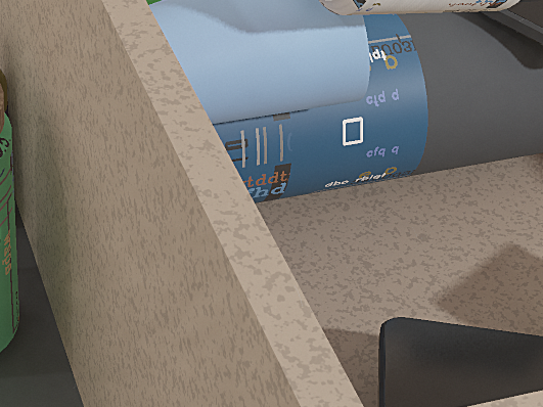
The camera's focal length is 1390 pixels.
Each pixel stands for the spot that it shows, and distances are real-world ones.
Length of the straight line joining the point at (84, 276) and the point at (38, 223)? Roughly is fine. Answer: 10 cm
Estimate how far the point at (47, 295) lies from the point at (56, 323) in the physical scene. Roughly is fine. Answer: 2 cm
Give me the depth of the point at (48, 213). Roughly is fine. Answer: 60 cm
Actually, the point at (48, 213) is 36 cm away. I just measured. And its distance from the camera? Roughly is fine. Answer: 36 cm
